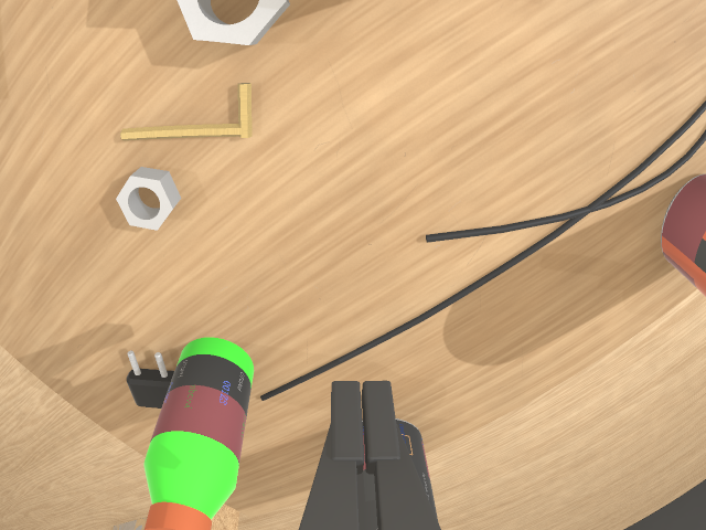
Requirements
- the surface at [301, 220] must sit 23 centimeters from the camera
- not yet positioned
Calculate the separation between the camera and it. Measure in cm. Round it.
20 centimeters
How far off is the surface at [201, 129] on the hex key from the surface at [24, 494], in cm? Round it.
252 centimeters
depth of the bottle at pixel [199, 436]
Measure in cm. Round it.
18 centimeters
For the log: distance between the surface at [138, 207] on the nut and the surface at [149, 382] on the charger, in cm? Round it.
12 centimeters
